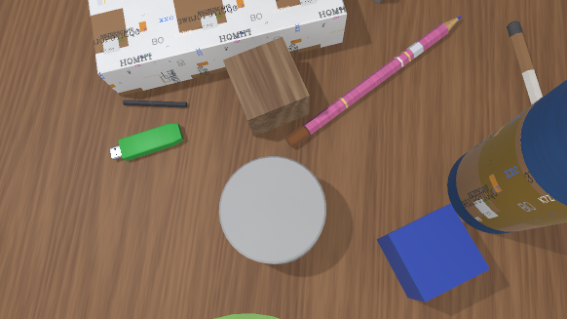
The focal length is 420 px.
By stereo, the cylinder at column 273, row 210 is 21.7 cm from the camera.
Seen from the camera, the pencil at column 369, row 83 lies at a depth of 25.6 cm.
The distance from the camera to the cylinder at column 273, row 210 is 21.7 cm.
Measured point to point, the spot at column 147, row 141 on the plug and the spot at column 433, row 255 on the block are 17.2 cm apart.
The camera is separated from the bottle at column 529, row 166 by 15.8 cm.
